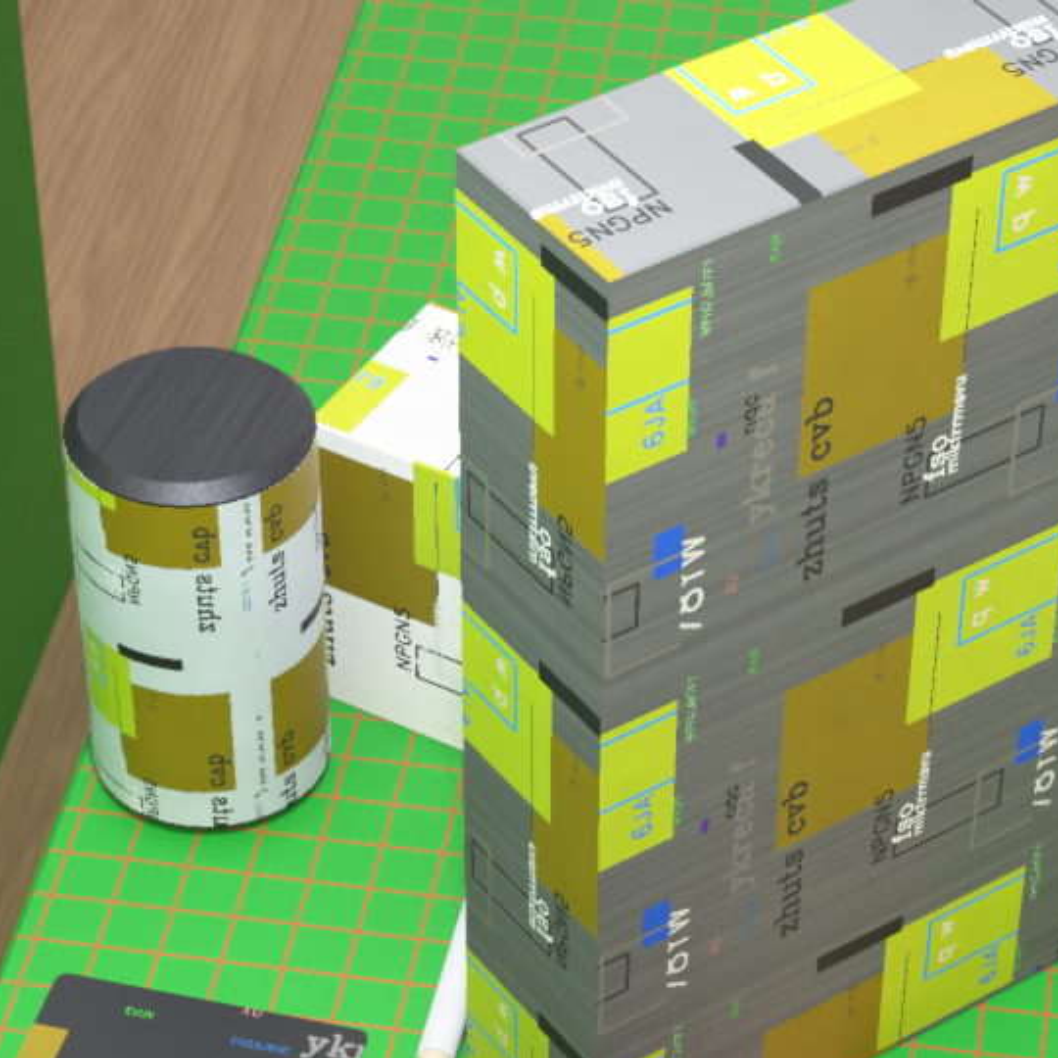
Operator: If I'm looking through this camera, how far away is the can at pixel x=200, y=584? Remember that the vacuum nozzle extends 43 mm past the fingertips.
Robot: 1038 mm
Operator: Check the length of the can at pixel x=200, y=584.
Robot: 133 mm
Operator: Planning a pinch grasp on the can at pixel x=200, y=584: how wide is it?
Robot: 64 mm
